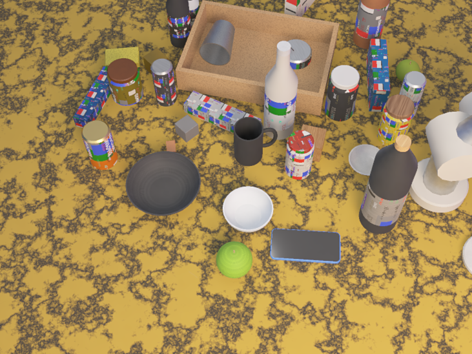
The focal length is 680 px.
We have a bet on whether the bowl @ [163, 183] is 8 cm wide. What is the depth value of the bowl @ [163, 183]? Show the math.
Physical size ≈ 17.4 cm
Endpoints: (126, 183), (200, 183)
Apparent size = 200 - 126 = 74 px
Distance = focal length · physical size / apparent size = 680 · 17.4 / 74 = 159.9 cm
